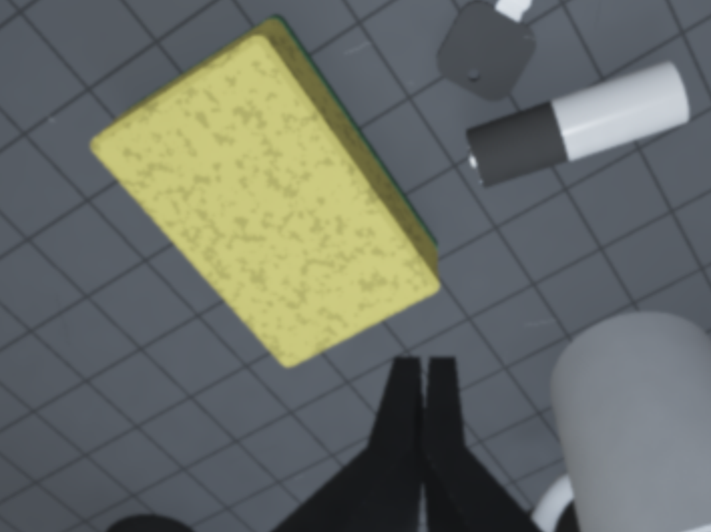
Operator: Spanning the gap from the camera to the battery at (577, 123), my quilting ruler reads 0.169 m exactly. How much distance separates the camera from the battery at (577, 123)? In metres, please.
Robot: The stated value is 0.169 m.
